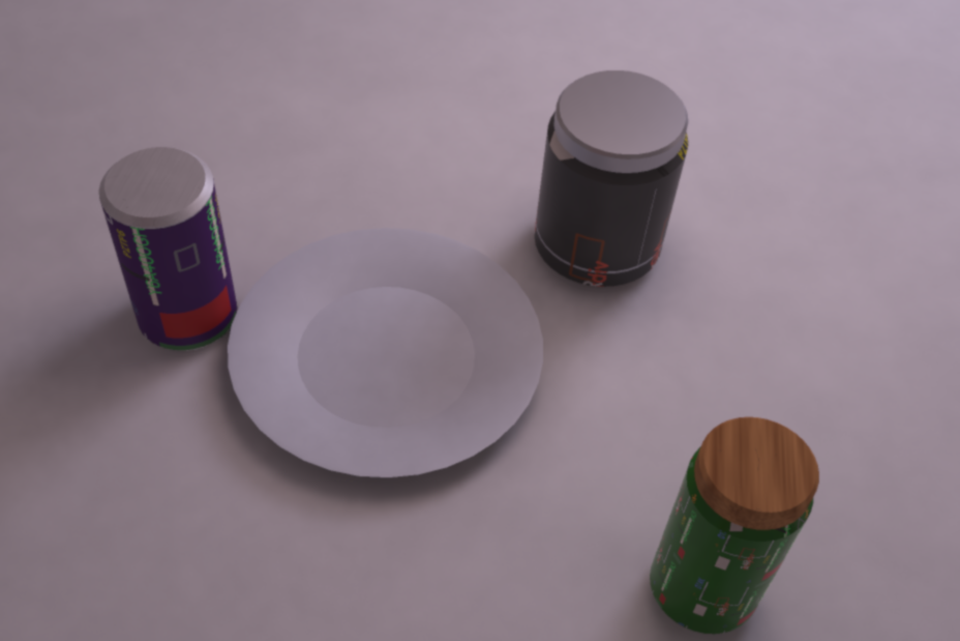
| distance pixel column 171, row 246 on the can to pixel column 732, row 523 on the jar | 13.7 inches. |
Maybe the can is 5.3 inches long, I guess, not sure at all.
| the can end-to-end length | 5.1 inches. |
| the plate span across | 7.9 inches. |
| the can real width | 2.5 inches. |
